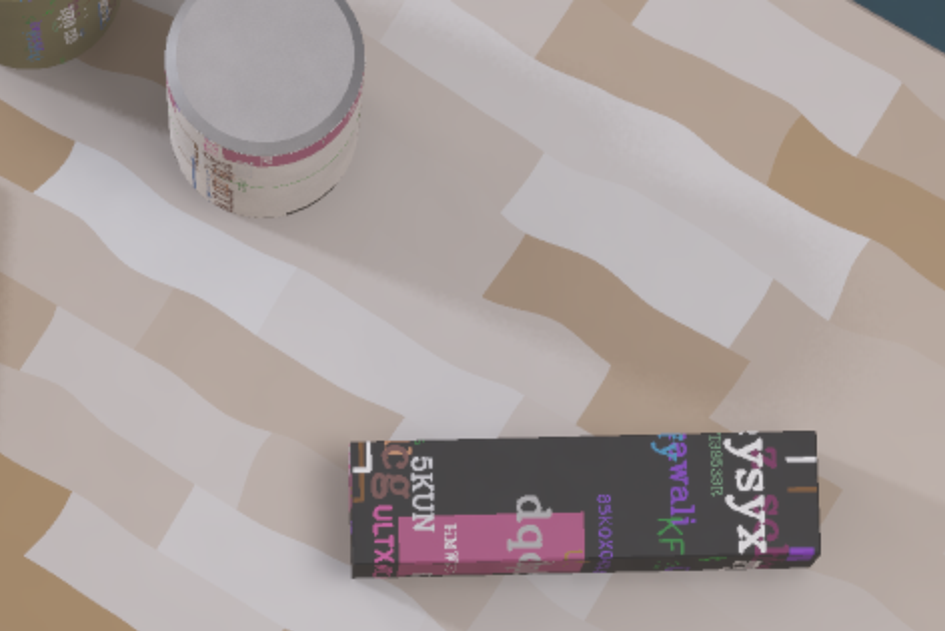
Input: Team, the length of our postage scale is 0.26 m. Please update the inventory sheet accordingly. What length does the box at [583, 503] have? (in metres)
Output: 0.18 m
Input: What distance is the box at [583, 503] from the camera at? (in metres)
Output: 1.68 m
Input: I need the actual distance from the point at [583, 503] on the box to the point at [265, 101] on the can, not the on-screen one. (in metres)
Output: 0.2 m
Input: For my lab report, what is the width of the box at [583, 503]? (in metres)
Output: 0.05 m
